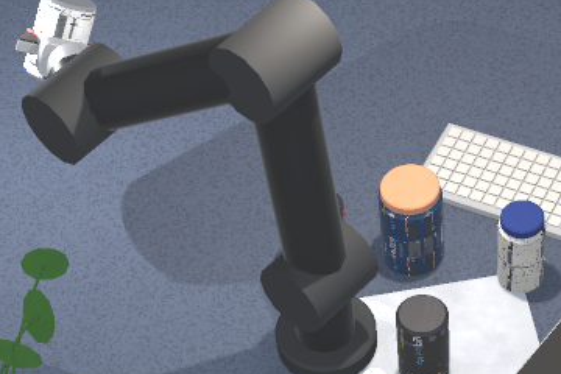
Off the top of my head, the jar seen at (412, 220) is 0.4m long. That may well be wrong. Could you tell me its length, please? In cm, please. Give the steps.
Depth ≈ 238.6 cm
Edges: (411, 165), (411, 275)
Size in the image = 275 - 165 = 110 px
Focal length ≈ 1800 px
Real size = depth × size in the image / focal length = 238.6 × 110 / 1800 = 14.6 cm
